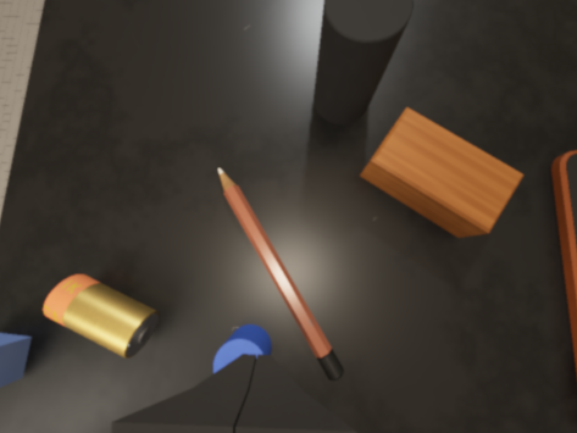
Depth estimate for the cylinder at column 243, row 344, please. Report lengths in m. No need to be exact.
~0.12 meters
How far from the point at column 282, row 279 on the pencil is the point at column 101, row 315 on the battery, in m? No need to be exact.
~0.09 meters
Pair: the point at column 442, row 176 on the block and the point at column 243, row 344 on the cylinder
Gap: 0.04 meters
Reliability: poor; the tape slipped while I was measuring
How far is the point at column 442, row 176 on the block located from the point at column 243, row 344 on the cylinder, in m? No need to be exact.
~0.13 meters
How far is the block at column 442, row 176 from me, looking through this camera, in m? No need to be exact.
~0.14 meters
